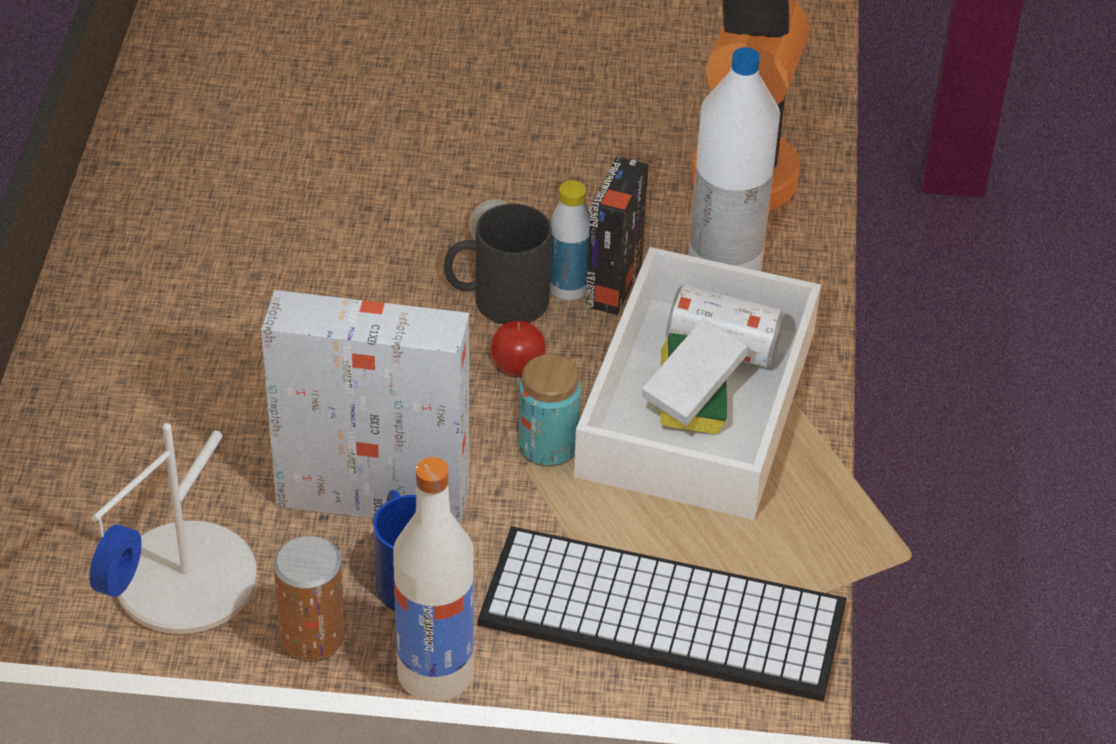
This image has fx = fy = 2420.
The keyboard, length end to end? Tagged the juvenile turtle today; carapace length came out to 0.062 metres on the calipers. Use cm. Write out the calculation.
Distance from the camera ≈ 246.7 cm
Edges: (494, 574), (834, 649)
Size in pixels = sqrt((834 - 494)^2 + (649 - 574)^2) = 348 px
True size = distance from the camera * size in pixels / focal length = 246.7 * 348 / 2420 = 35.5 cm
